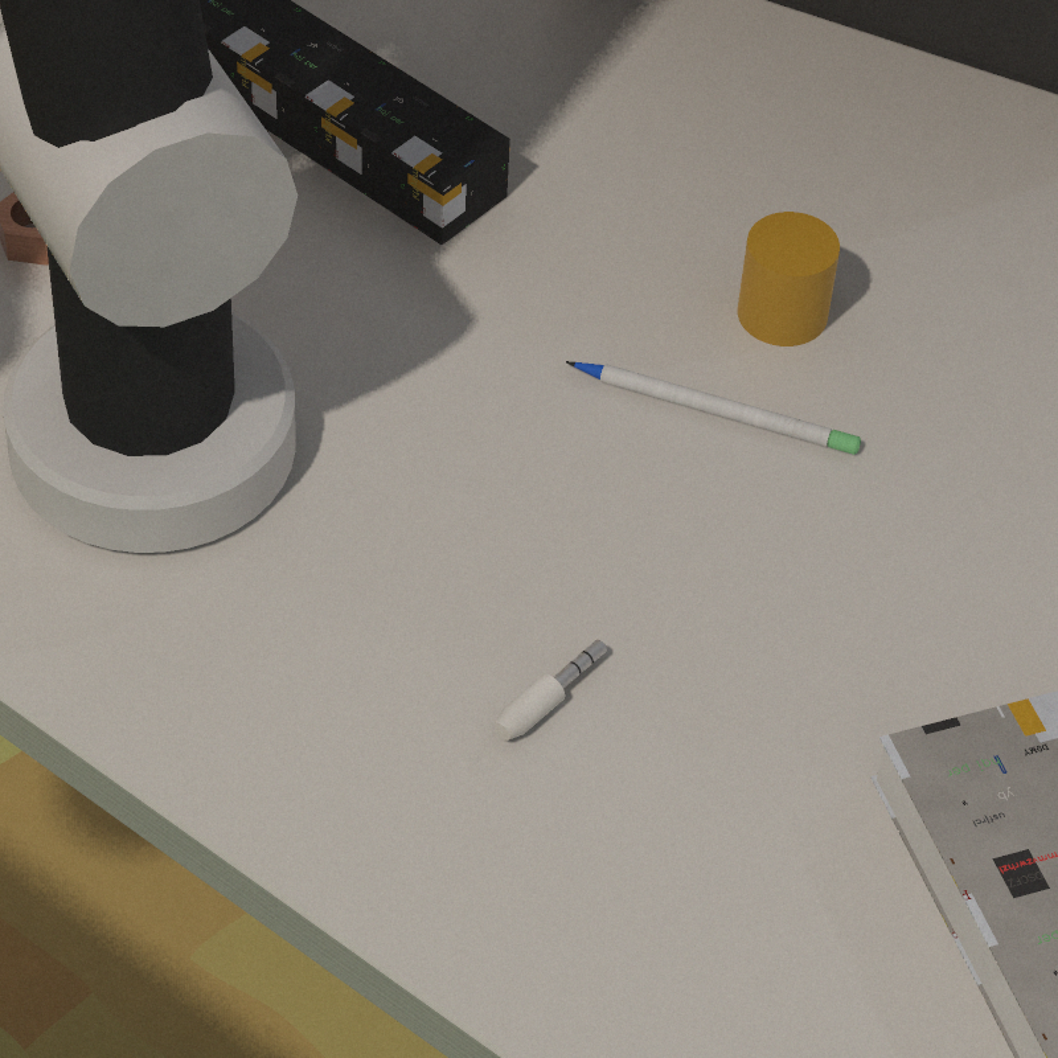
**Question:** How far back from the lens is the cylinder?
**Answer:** 50.9 in.

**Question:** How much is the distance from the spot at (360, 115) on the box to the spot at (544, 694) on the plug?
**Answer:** 12.6 in.

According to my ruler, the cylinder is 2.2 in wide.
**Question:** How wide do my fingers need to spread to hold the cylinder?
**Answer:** 2.2 in.

